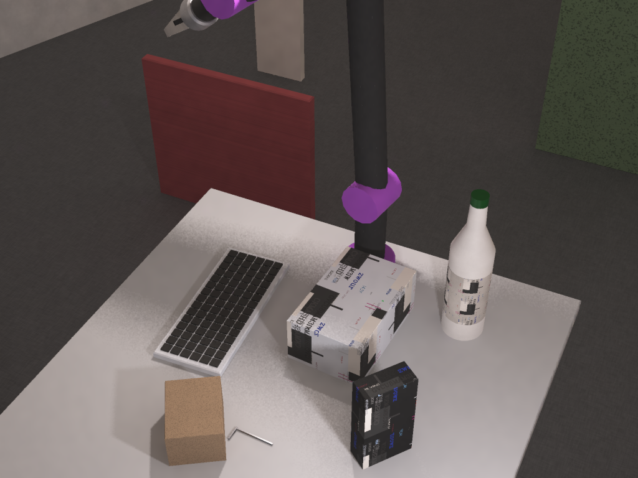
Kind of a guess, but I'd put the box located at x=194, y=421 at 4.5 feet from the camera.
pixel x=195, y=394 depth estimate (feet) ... 4.8
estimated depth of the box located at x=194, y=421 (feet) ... 4.7
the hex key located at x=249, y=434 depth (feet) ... 4.9
